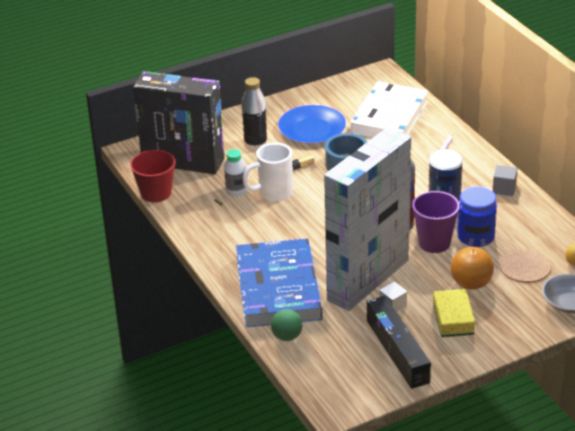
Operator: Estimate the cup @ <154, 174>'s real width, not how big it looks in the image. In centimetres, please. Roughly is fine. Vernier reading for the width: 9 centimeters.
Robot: 9 centimeters
